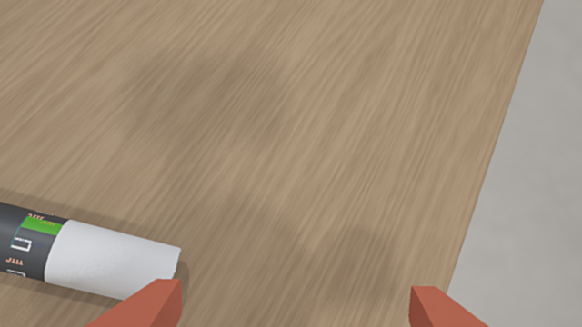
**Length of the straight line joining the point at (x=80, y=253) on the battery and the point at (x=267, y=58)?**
121 mm

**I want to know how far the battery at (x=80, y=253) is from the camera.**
139 mm

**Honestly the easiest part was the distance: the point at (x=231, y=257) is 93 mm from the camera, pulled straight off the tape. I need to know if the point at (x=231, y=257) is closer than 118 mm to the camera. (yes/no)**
yes

